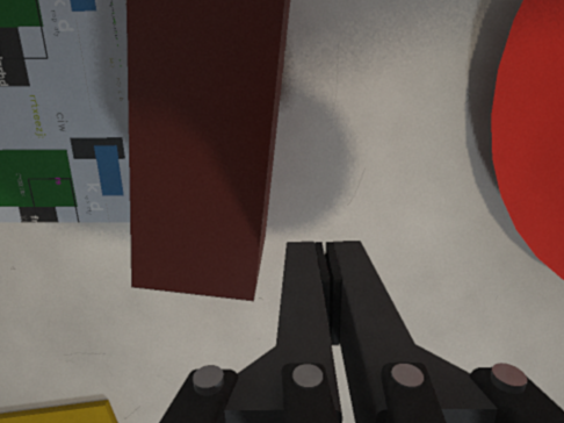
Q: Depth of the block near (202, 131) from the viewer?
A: 3.9 inches
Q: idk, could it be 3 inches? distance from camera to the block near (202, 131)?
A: 3.9 inches
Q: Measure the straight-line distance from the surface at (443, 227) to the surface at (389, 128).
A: 1.9 inches
